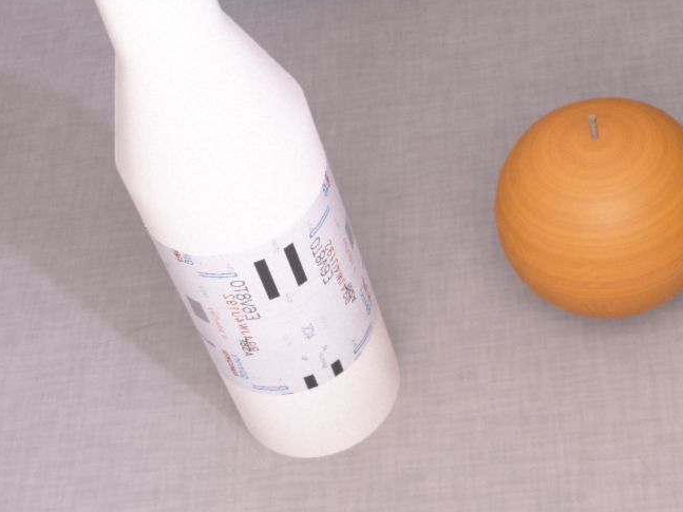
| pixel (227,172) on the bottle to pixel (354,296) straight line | 8.4 cm |
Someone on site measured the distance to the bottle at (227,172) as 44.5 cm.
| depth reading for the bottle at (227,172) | 44.5 cm |
